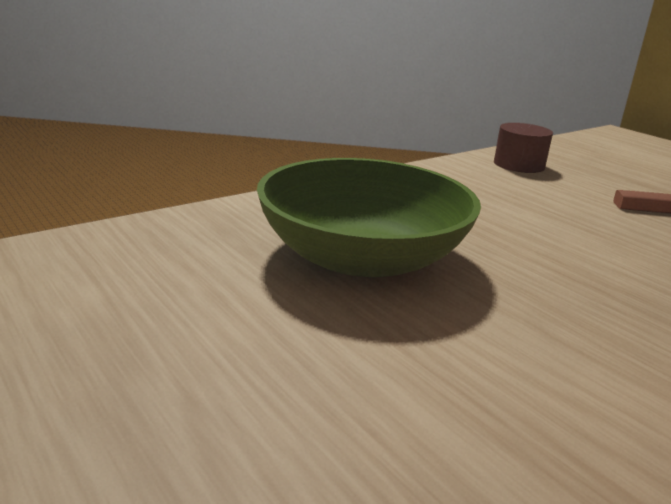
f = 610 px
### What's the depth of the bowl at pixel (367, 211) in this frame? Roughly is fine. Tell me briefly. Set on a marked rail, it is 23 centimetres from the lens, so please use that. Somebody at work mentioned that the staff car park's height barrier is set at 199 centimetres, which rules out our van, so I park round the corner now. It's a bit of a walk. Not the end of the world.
23 centimetres.

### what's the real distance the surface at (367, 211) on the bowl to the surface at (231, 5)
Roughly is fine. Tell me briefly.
227 centimetres

